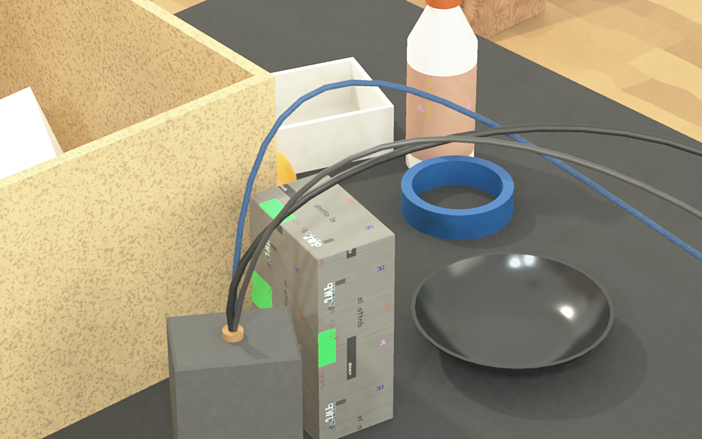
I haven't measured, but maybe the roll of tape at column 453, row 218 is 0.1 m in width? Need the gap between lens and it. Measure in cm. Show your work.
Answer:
Actual size ≈ 9.2 cm
Edge pixels: (401, 197), (513, 197)
Size in the image = 513 − 401 = 112 px
Focal length ≈ 2370 px
Depth = focal length × actual size ÷ size in the image = 2370 × 9.2 ÷ 112 = 194.7 cm
